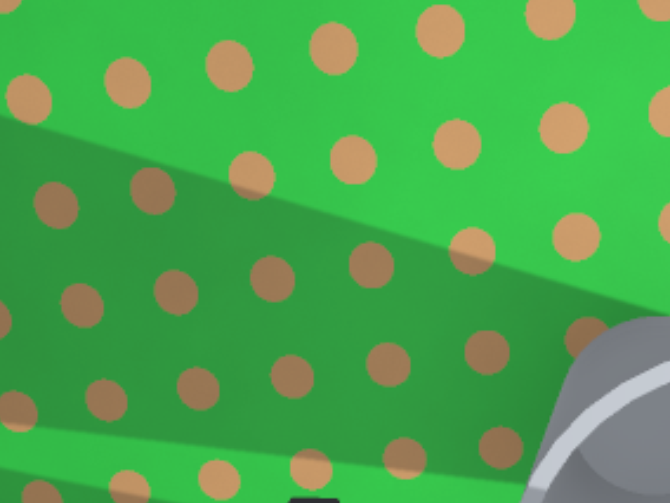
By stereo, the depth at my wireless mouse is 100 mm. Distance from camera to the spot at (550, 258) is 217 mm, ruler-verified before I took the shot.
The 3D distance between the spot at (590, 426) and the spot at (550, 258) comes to 107 mm.
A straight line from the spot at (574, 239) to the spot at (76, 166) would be 153 mm long.
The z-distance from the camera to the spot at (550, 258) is 217 mm.
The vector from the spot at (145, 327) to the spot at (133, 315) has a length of 5 mm.
